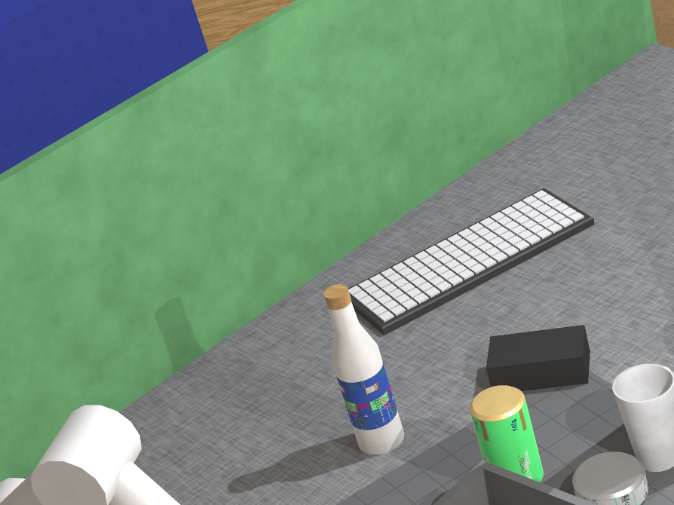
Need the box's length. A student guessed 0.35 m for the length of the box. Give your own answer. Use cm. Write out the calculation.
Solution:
Distance from the camera: about 233.1 cm
Edge pixels: (486, 366), (590, 353)
Size in pixels = sqrt((590 - 486)^2 + (366 - 353)^2) = 105 px
Focal length: about 1830 px
Real size = distance from the camera * size in pixels / focal length = 233.1 * 105 / 1830 = 13.4 cm
